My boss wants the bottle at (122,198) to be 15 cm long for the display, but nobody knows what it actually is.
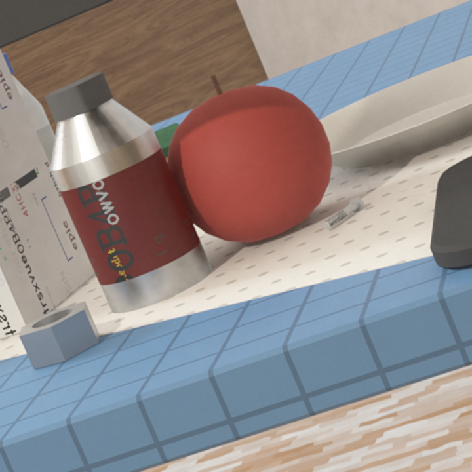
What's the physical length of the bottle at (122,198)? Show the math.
Distance ≈ 86.2 cm
Edge pixels: (73, 83), (165, 299)
Size in the image = √((165 − 73)² + (299 − 83)²) = 235 px
Focal length ≈ 1840 px
Physical size = distance × size in the image ÷ focal length = 86.2 × 235 ÷ 1840 = 11.0 cm
